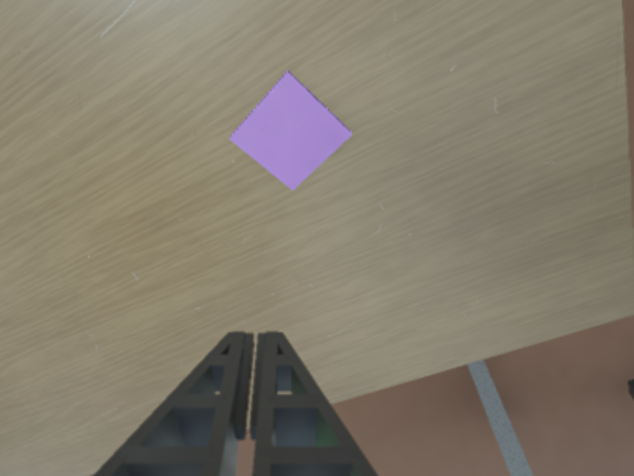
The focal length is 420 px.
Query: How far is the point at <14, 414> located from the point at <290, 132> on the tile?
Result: Roughly 468 mm.
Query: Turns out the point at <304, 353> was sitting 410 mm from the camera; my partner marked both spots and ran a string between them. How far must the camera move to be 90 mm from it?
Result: That comes to 320 mm.
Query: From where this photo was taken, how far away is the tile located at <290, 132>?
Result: 270 mm.
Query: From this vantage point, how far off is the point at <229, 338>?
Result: It's 108 mm away.
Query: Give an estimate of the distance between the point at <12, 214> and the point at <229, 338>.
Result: 281 mm
